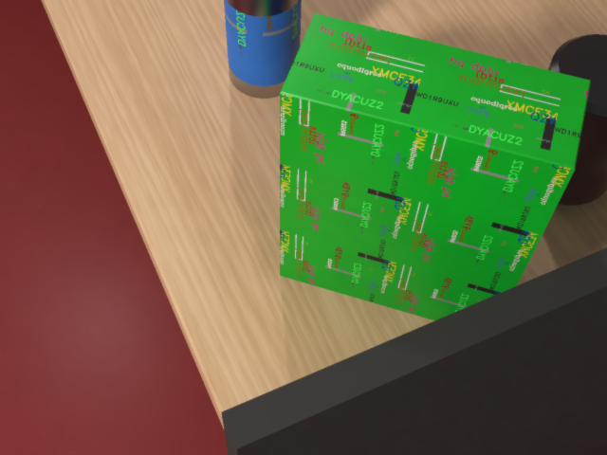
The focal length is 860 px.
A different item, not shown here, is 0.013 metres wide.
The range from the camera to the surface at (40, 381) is 1.27 metres.
